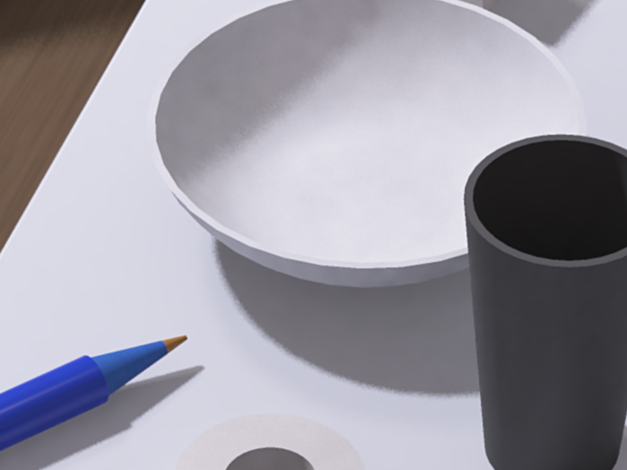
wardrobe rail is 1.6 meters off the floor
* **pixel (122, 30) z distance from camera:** 2.9 meters
